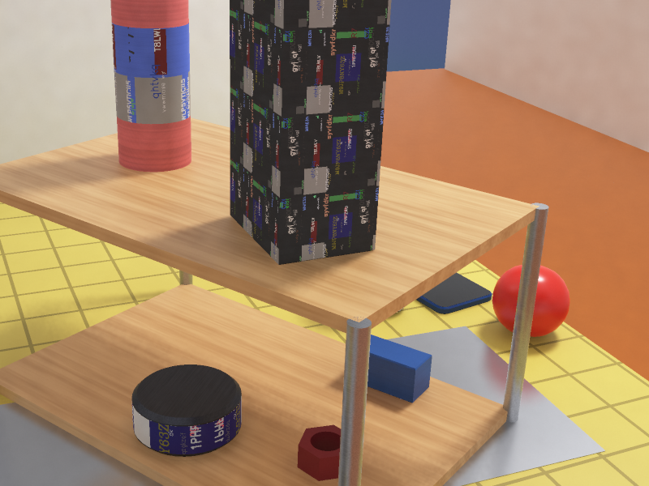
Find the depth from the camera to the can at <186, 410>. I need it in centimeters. About 68.1 centimeters
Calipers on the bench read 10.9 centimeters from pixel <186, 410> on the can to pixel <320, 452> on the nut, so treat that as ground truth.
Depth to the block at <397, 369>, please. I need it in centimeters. About 78.7 centimeters
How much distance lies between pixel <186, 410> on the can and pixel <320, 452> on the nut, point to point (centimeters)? 10.9 centimeters
